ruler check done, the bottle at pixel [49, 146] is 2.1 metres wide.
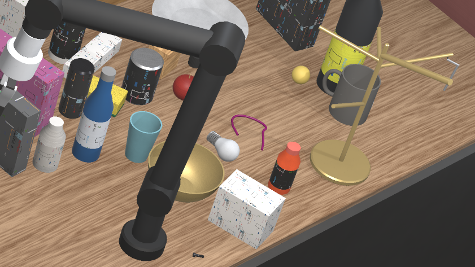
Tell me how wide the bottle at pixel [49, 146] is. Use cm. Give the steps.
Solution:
2.1 metres can't be right, so I'll go by the picture.
Distance from the camera ≈ 429.1 cm
Edges: (38, 141), (62, 147)
Apparent span = √((62 − 38)² + (147 − 141)²) = 25 px
Focal length ≈ 2080 px
Physical span = distance from the camera × apparent span / focal length = 429.1 × 25 / 2080 = 5.2 cm
